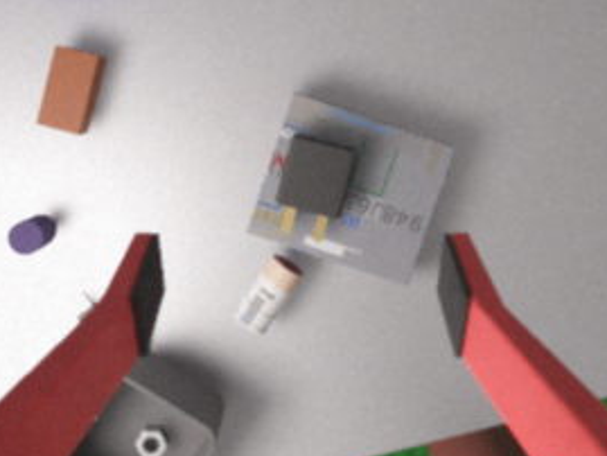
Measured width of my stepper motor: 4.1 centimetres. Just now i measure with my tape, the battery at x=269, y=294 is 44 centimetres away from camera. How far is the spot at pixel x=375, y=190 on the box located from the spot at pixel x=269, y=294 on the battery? 10.2 centimetres.
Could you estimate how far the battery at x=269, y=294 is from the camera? 44 centimetres.
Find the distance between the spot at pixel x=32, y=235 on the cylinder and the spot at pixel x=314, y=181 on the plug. 19.9 centimetres.
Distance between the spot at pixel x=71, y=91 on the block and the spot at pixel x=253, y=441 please 28.7 centimetres.
